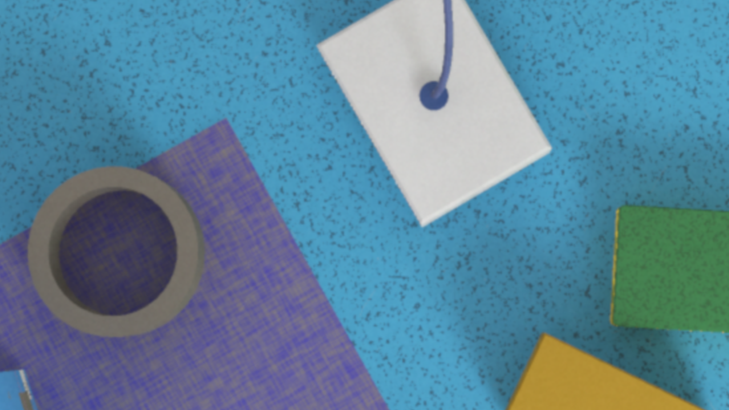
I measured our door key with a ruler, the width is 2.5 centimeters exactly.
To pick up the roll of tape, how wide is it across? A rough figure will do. 10 centimeters
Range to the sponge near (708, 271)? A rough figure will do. 175 centimeters
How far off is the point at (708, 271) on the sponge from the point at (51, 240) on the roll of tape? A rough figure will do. 39 centimeters
